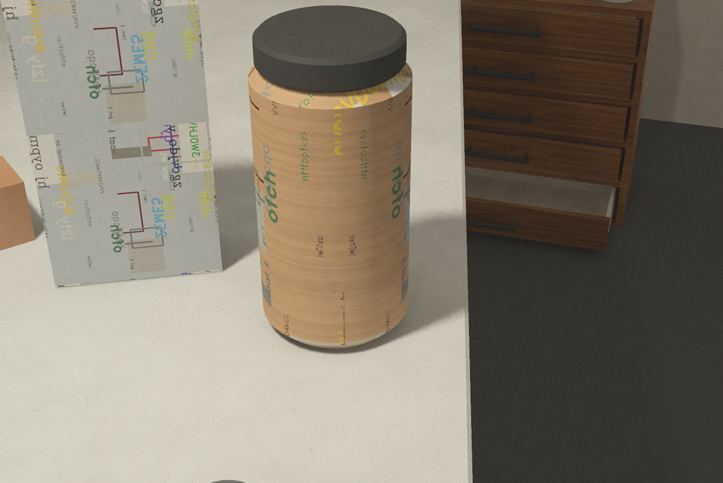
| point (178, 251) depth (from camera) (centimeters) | 55.7 |
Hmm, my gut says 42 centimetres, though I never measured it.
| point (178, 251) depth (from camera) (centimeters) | 55.7 |
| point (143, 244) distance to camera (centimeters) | 55.1 |
